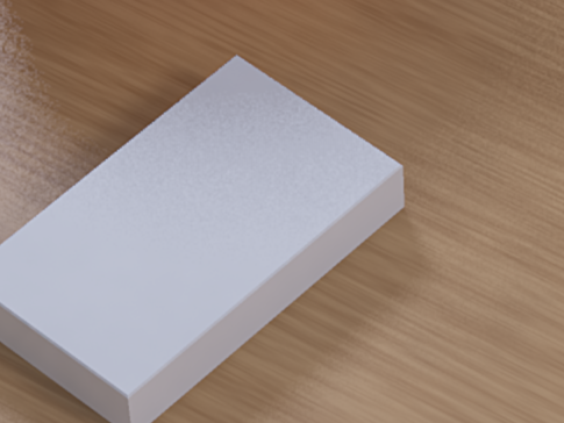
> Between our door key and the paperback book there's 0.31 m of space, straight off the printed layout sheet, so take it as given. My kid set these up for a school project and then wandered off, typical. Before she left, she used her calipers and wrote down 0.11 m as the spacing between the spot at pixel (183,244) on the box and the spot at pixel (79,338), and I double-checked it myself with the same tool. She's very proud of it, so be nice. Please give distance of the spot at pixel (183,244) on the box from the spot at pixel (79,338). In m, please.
0.11 m.
